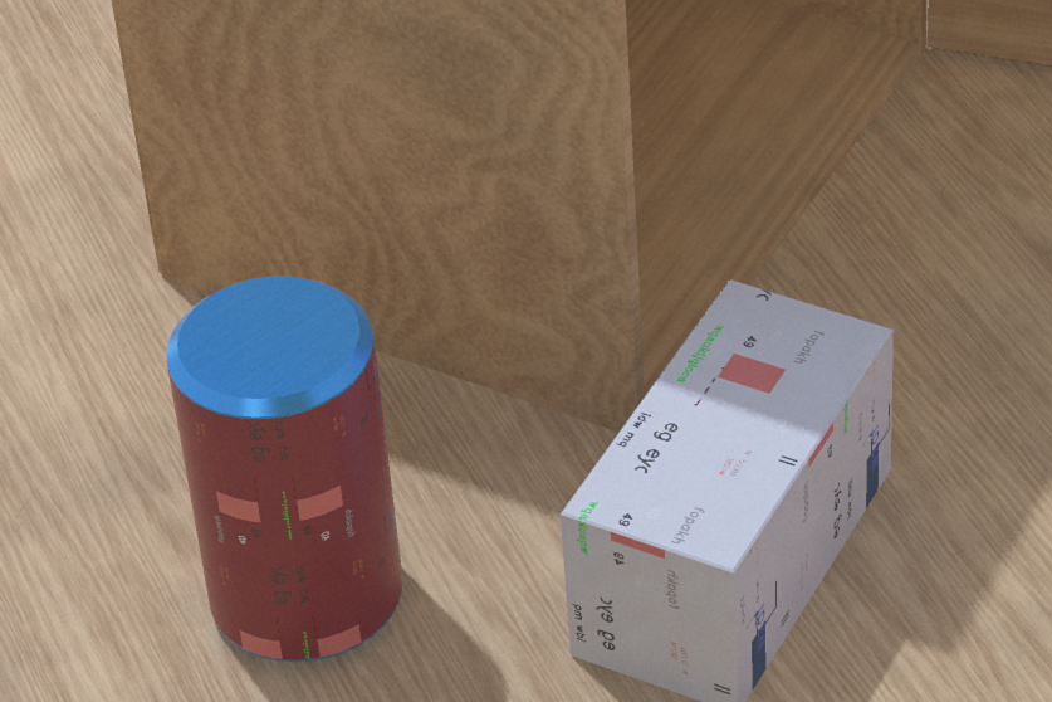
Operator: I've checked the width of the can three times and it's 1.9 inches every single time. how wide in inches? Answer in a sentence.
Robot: Measured across, the can comes to 1.9 inches.
